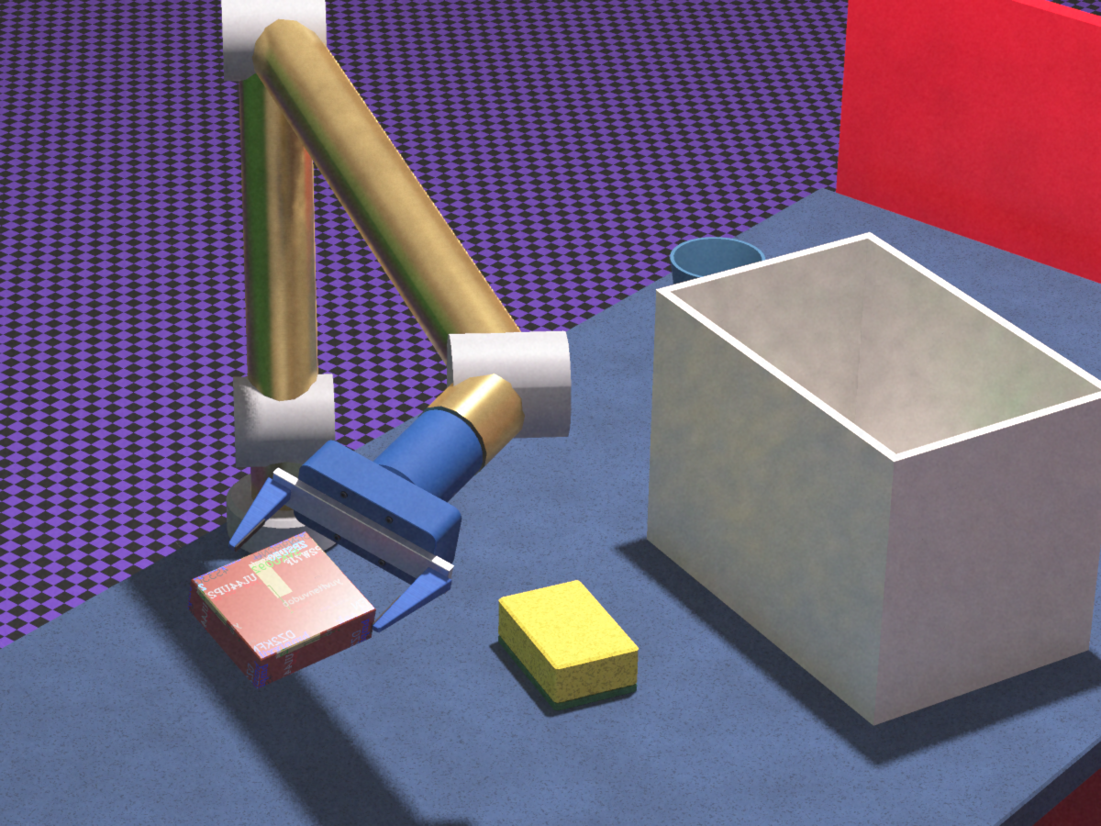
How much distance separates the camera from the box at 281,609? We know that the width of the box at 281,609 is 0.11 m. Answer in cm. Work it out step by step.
True size = 11.0 cm (as stated)
Endpoints: (214, 638), (347, 579)
Size in the image = √((347 - 214)² + (638 - 579)²) = 145 px
Focal length ≈ 3420 px
Distance from the camera = focal length × true size / size in the image = 3420 × 11.0 / 145 = 259.4 cm
